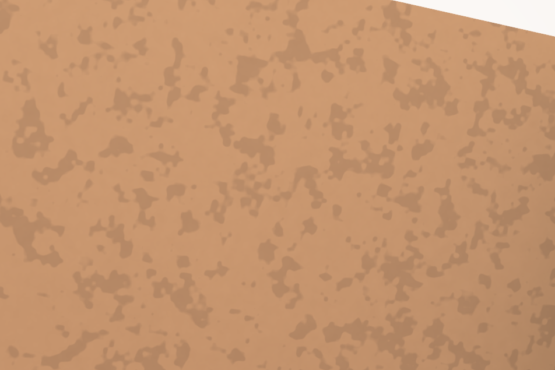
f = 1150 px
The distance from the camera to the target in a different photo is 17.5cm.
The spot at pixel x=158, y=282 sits 21.3cm from the camera.
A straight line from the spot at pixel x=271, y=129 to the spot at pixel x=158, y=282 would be 3.5cm long.
